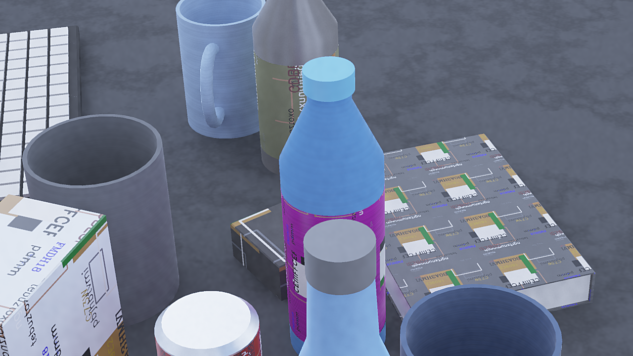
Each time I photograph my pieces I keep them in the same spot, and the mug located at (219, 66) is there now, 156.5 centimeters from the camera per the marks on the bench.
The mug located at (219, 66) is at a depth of 156.5 centimeters.
